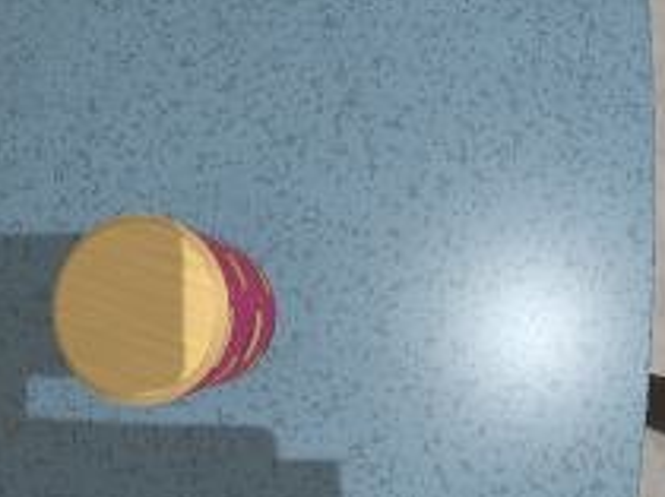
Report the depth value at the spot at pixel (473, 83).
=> Roughly 372 mm.
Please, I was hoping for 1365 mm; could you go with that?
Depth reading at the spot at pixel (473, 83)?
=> That's 372 mm.
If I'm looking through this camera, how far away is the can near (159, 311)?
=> Looks like 263 mm.
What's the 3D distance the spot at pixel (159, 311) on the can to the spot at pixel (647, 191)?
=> It comes to 257 mm.
